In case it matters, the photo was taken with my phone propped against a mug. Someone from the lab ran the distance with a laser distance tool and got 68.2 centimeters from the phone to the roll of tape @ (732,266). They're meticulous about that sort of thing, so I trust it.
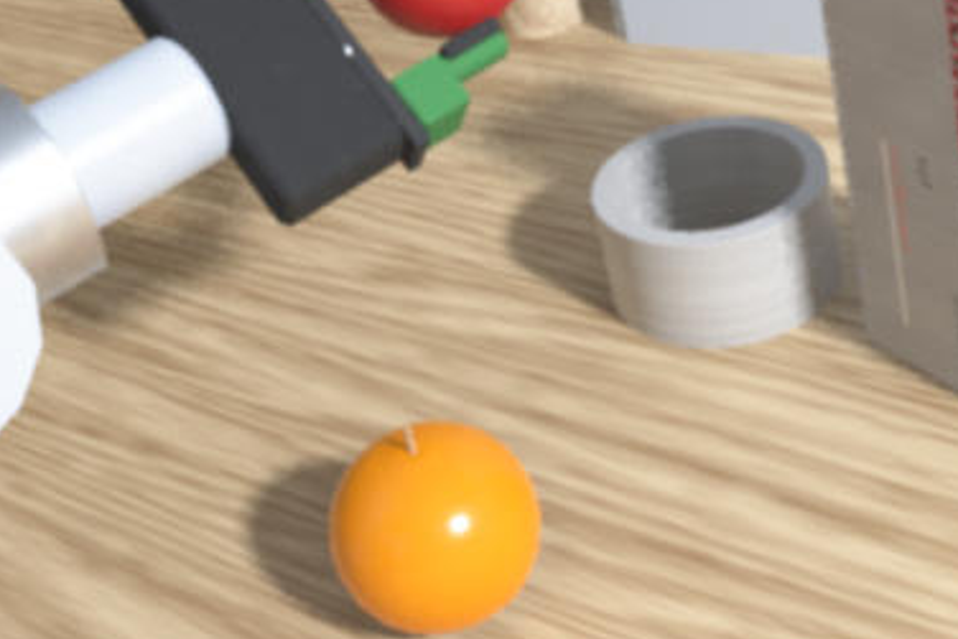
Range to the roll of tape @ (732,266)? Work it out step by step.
Distance = 68.2 cm (your figure)
Answer: 68.2 cm
